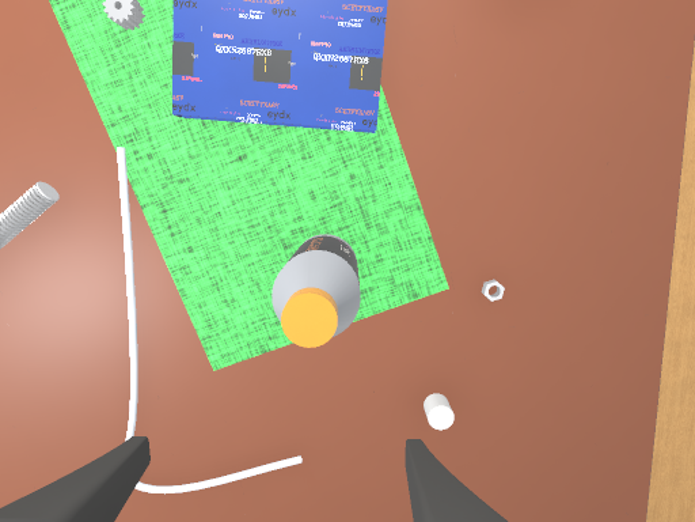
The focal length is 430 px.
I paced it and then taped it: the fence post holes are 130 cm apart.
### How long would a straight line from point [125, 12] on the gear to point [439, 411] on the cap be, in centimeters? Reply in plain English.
The direct distance between point [125, 12] on the gear and point [439, 411] on the cap works out to 41cm.

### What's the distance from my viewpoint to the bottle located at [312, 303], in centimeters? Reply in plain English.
The bottle located at [312, 303] sits 22.8cm from the camera.

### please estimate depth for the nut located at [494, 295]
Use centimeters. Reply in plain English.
The z-distance from the camera to the nut located at [494, 295] is 38.3cm.

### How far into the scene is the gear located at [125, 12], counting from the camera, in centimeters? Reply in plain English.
The distance between the lens and the gear located at [125, 12] is 33.1cm.

